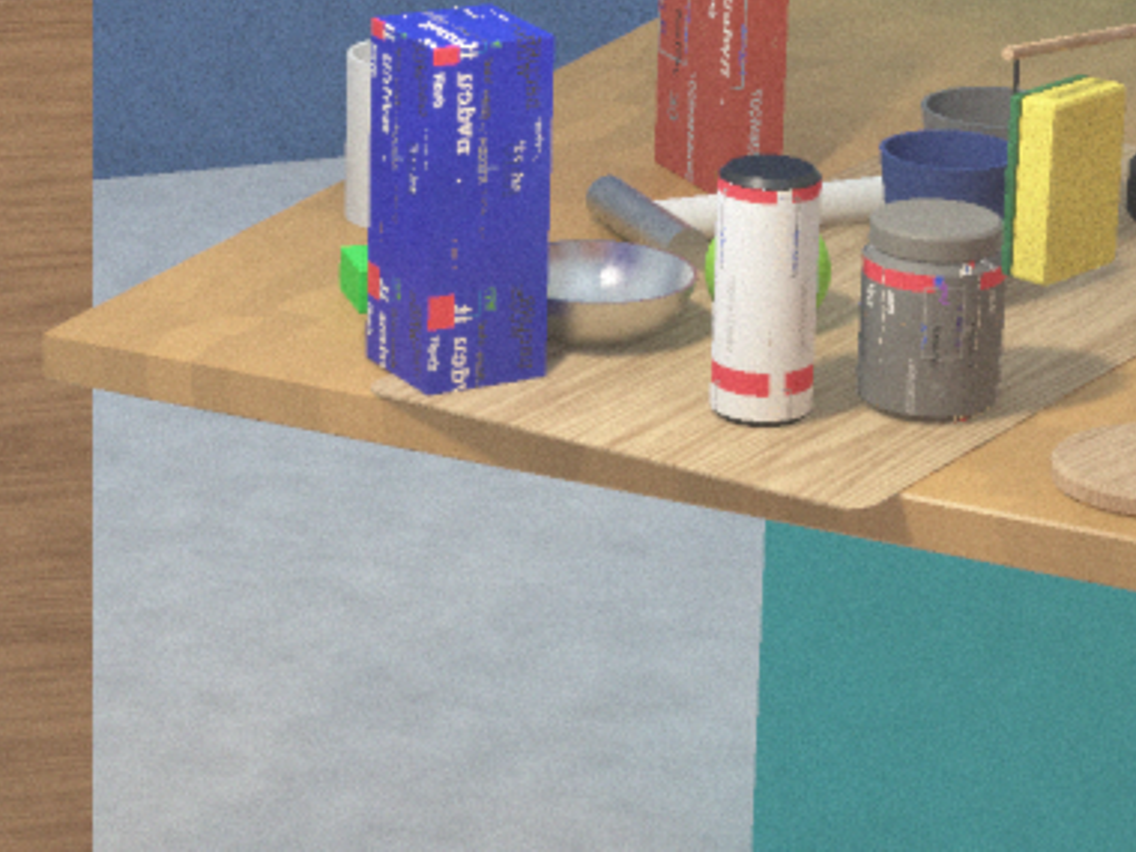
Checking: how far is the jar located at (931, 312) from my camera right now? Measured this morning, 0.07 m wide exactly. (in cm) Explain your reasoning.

True span = 7.0 cm (from the question)
Endpoints: (862, 308), (1003, 315)
Apparent span = sqrt((1003 - 862)^2 + (315 - 308)^2) = 141 px
Focal length ≈ 4760 px
Depth = focal length * true span / apparent span = 4760 * 7.0 / 141 = 236.3 cm
